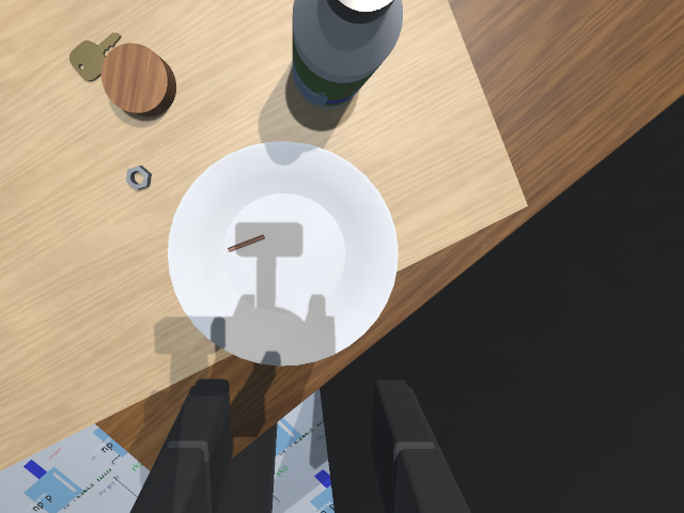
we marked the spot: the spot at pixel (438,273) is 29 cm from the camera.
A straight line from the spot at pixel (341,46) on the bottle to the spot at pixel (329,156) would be 9.7 cm long.
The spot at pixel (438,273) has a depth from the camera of 29 cm.
